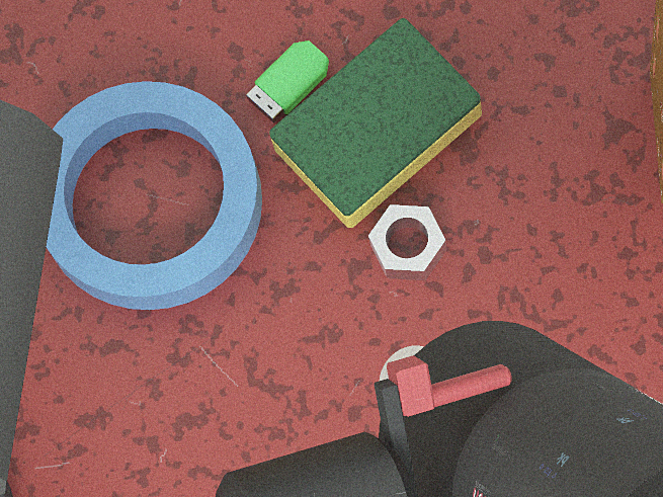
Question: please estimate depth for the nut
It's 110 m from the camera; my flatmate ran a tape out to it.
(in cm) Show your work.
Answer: 110 m can't be right, so I'll go by the picture.
Real span ≈ 3.3 cm
Edges: (377, 257), (438, 227)
Apparent span = √((438 - 377)² + (257 - 227)²) = 68 px
Focal length ≈ 2720 px
Depth = focal length · real span / apparent span = 2720 · 3.3 / 68 = 132.0 cm
